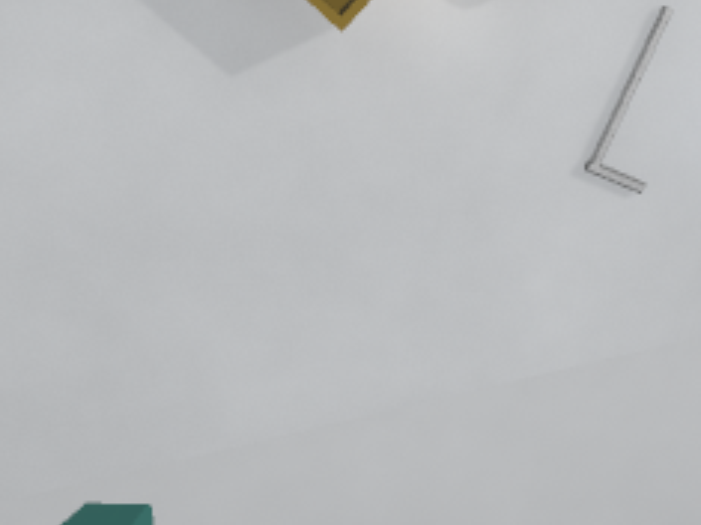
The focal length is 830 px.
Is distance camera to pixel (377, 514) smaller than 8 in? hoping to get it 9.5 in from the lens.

no

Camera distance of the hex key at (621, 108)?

8.6 in

